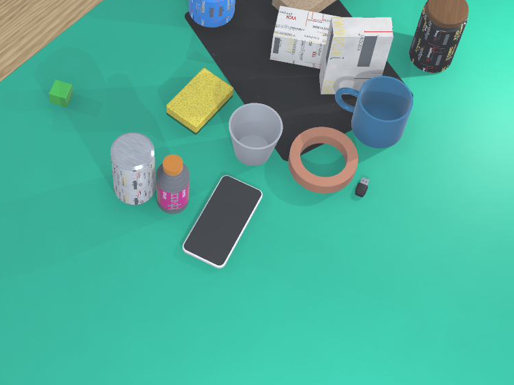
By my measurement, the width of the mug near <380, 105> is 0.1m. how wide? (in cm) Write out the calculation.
Physical size ≈ 10.0 cm (your figure)
Answer: 10.0 cm
